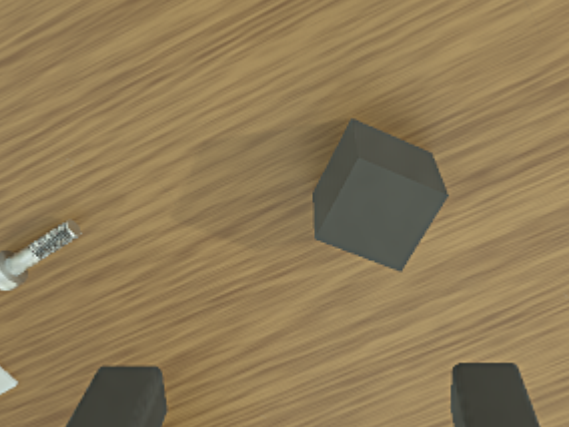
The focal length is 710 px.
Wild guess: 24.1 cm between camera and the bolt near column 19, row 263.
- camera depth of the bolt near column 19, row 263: 28.9 cm
